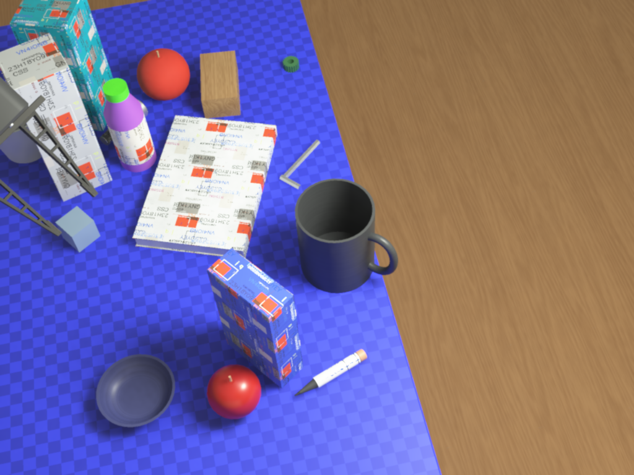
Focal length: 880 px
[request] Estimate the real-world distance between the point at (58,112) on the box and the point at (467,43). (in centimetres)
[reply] 157.3cm
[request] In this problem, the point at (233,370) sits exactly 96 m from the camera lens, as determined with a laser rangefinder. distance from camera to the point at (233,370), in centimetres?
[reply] I think there's been a mix-up: it looks like 96cm, not 96 m.
